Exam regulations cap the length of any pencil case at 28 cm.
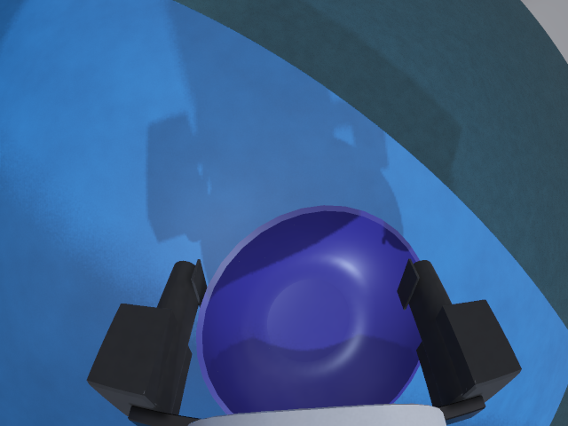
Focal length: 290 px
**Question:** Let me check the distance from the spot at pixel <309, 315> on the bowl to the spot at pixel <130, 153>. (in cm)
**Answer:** Roughly 15.5 cm

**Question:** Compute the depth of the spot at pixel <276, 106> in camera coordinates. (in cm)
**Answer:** Roughly 19.2 cm

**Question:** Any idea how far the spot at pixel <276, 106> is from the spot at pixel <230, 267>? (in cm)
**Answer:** Roughly 11.7 cm

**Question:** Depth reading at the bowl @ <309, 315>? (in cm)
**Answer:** Roughly 17.5 cm

